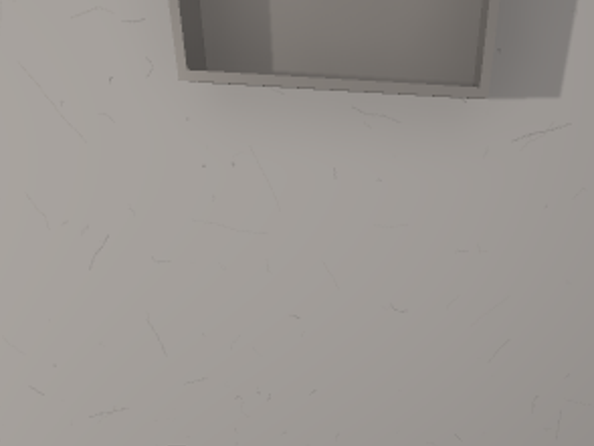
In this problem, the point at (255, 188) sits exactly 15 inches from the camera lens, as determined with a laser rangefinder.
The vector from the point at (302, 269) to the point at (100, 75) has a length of 7 inches.
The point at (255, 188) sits 15 inches from the camera.
